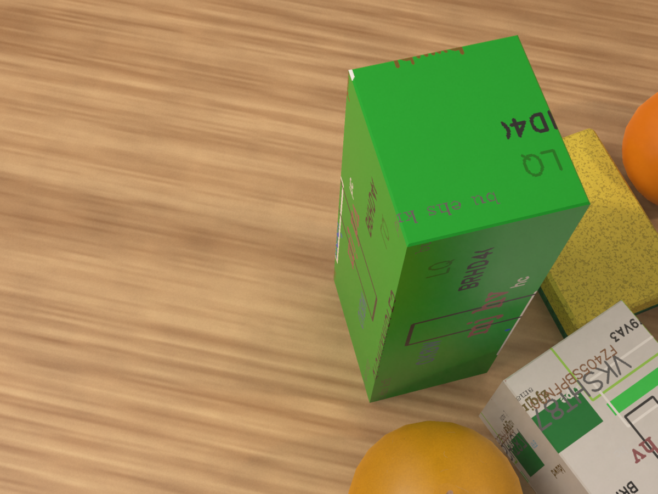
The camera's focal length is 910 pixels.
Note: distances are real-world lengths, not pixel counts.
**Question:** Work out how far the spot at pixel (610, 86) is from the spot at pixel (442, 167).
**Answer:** Approx. 30 centimetres.

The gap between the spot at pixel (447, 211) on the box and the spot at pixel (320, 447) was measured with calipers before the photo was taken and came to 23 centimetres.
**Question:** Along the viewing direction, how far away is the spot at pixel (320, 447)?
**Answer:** Approx. 53 centimetres.

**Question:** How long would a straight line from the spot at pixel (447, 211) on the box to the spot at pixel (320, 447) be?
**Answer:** 23 centimetres.

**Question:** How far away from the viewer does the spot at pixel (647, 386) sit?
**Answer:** Approx. 47 centimetres.

